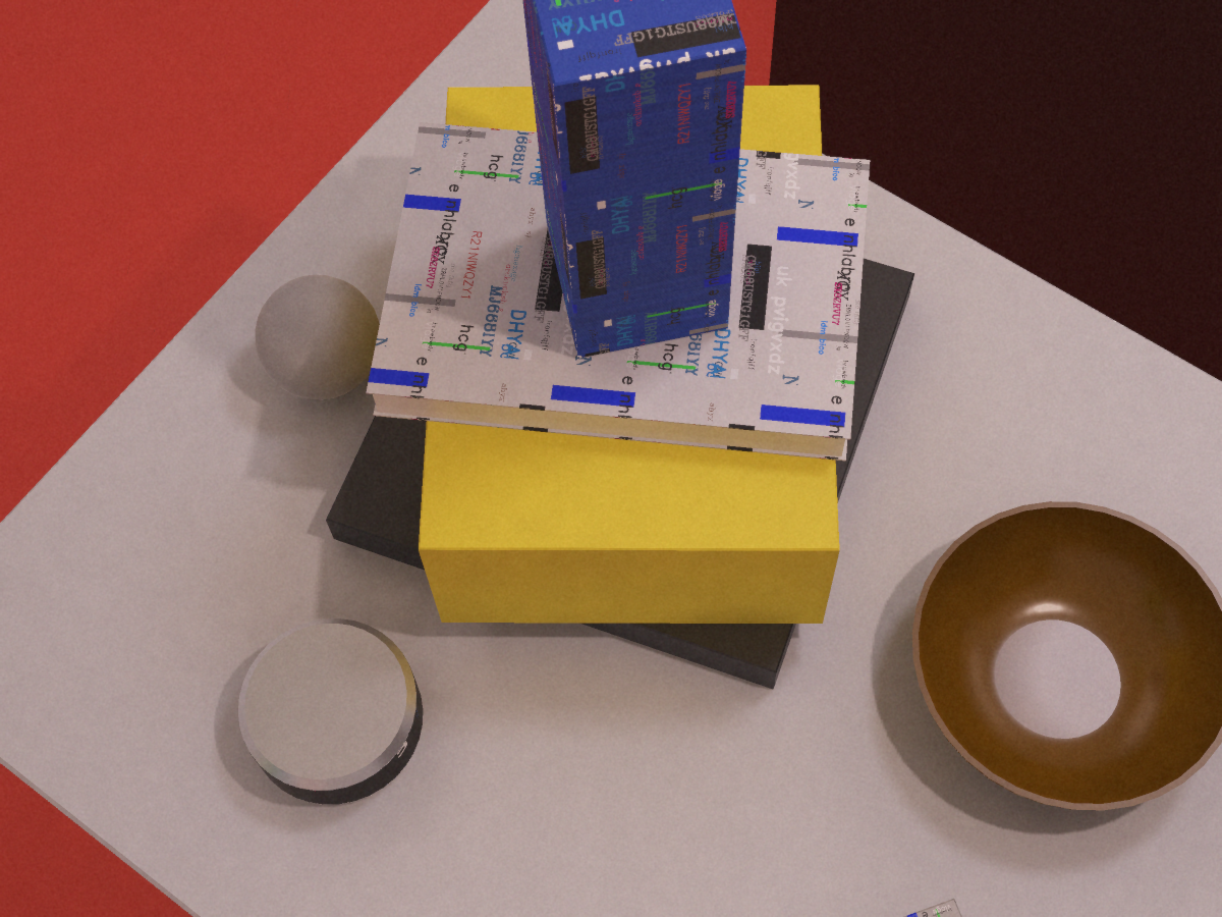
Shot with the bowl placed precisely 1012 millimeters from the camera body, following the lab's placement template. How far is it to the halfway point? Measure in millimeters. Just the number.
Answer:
506
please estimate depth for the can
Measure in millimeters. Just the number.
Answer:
972
